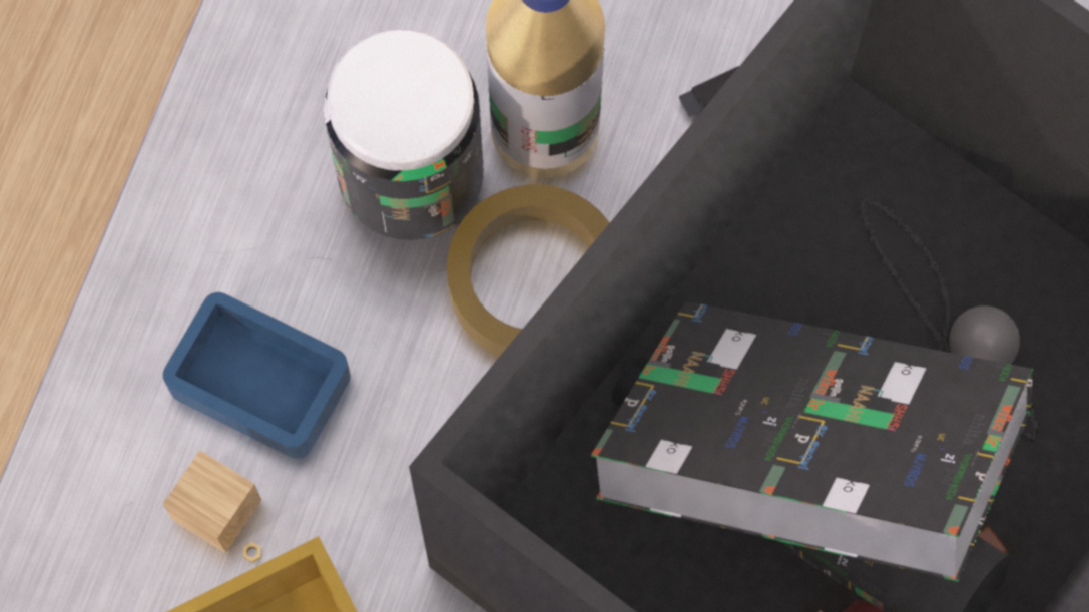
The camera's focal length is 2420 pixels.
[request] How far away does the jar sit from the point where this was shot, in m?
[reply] 1.3 metres
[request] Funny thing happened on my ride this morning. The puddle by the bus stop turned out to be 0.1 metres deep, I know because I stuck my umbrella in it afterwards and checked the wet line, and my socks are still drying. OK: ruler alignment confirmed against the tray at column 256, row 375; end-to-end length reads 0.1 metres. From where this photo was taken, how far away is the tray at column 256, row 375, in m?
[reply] 1.4 metres
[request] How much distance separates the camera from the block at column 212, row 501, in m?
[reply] 1.4 metres
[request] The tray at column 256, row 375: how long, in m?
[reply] 0.1 metres
